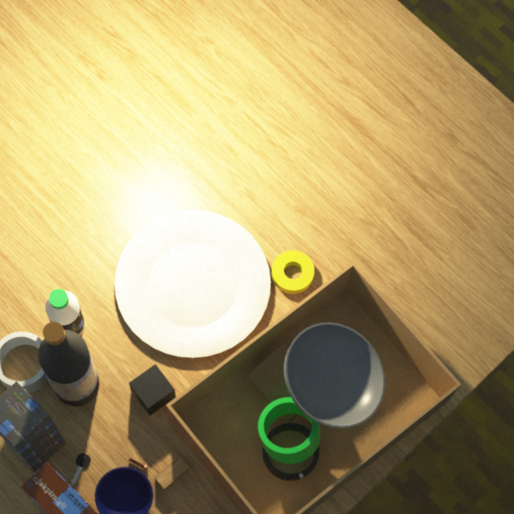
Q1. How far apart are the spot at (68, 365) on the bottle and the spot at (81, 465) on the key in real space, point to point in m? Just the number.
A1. 0.23

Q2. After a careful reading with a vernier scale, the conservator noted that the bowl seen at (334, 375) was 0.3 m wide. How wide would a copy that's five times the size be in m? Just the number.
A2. 1.5

